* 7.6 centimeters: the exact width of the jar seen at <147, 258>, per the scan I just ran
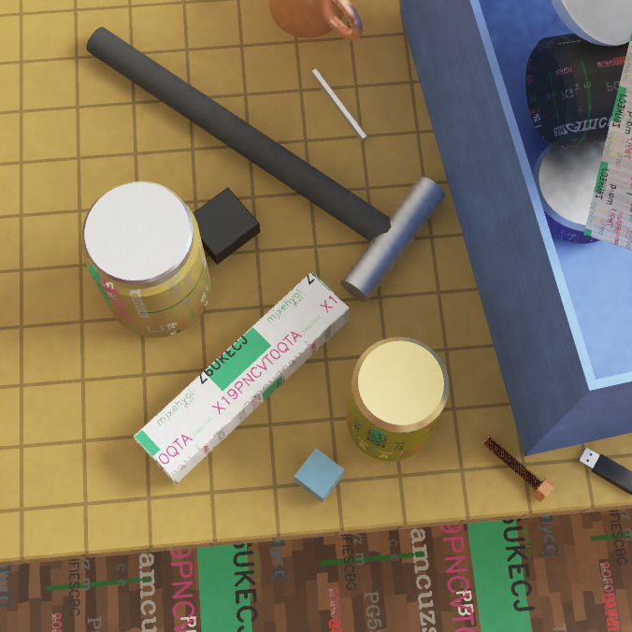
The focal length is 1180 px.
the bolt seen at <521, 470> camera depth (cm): 83.7
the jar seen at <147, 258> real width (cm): 7.6
